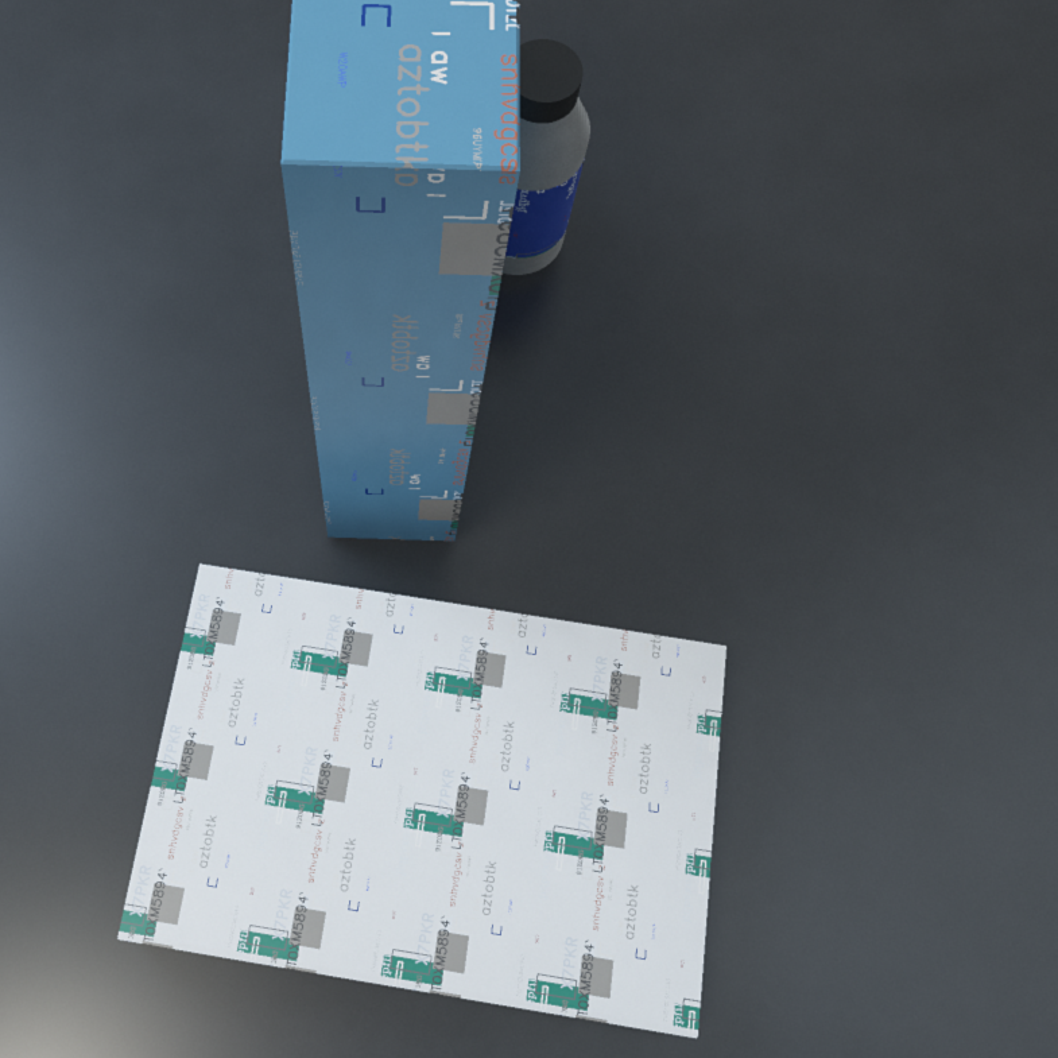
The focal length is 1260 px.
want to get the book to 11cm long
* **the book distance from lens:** 47.6cm
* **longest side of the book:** 21.2cm
